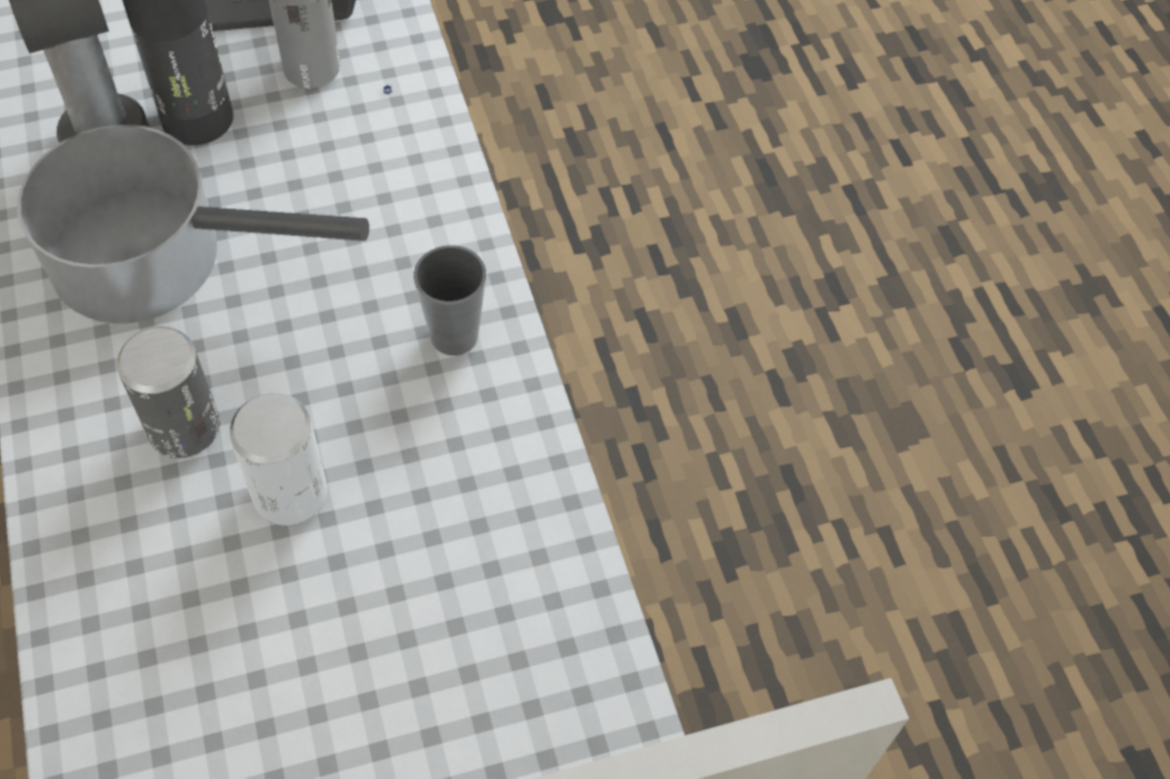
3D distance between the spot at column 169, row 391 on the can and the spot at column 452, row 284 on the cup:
28.3 centimetres.
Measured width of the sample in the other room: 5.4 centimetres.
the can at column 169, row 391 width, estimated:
6.4 centimetres.
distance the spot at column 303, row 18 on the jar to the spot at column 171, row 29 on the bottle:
14.5 centimetres.
